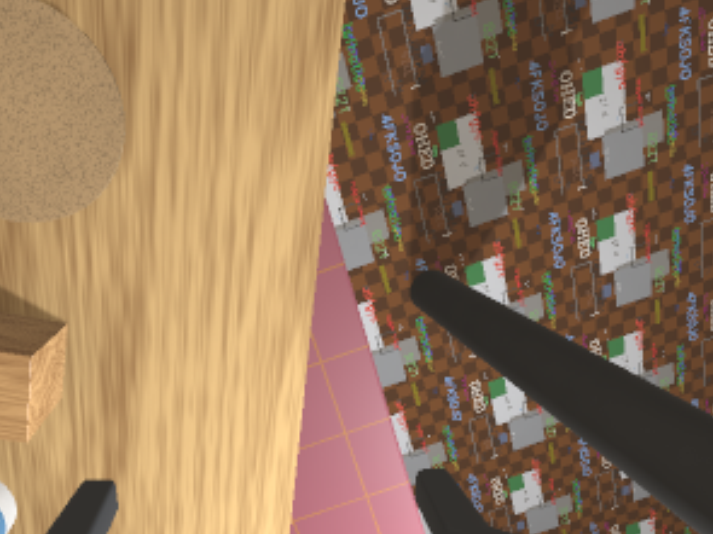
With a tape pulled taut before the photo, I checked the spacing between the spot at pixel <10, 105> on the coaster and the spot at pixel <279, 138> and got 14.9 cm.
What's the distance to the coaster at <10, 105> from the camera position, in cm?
About 23.5 centimeters
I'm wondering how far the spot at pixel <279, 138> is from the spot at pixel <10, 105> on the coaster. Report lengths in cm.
14.9 centimeters
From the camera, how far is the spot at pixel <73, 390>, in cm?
About 27.6 centimeters
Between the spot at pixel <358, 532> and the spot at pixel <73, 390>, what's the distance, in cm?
About 25 centimeters
